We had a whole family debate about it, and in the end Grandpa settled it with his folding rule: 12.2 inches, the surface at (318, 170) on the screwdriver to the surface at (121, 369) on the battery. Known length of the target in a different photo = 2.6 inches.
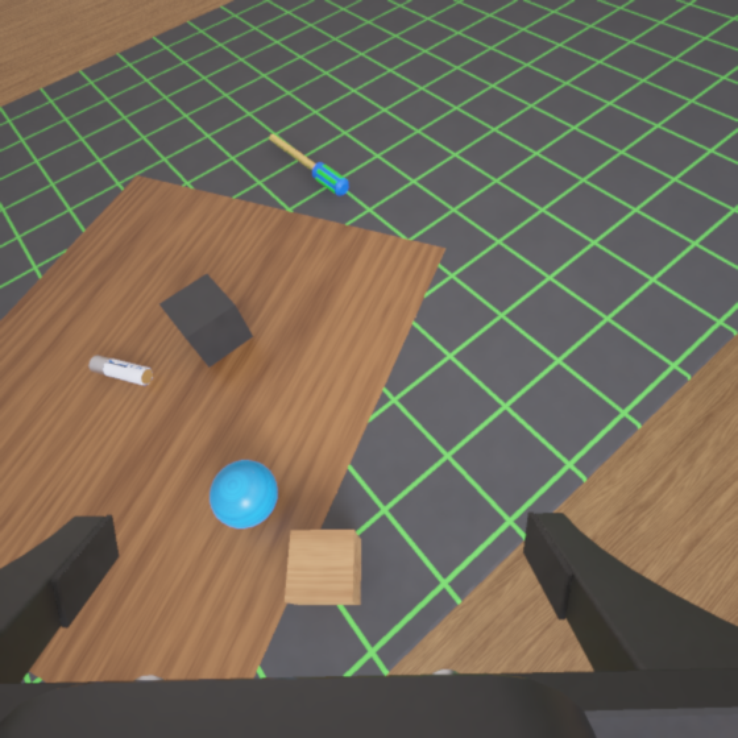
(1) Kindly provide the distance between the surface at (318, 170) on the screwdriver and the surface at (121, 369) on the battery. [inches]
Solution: 12.2 inches
